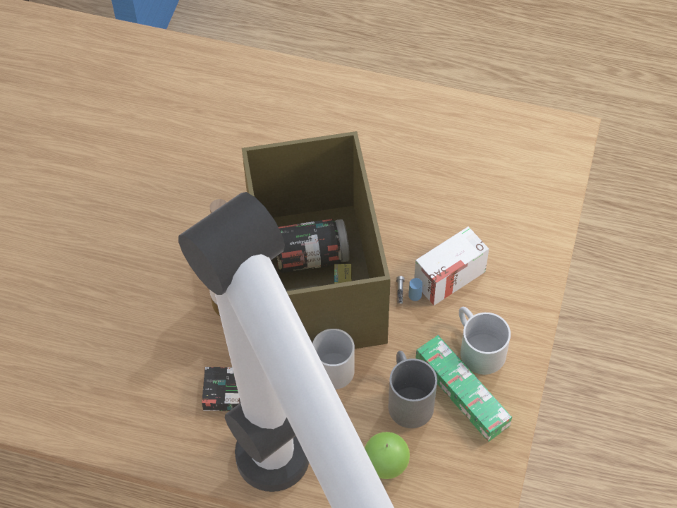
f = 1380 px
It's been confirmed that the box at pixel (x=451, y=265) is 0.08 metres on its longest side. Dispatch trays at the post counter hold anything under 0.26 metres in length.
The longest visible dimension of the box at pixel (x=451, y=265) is 0.08 metres.
